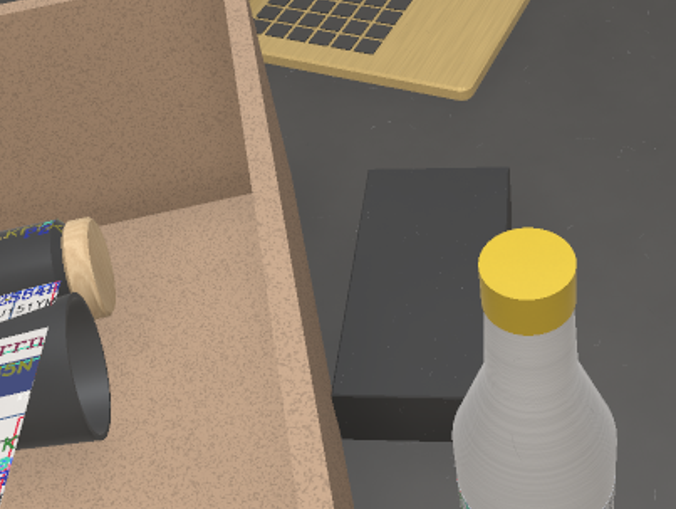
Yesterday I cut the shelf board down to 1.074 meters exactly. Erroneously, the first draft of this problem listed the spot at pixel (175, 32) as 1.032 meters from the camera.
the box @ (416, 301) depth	0.578 meters.
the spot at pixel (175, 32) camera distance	0.616 meters.
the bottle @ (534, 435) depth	0.364 meters.
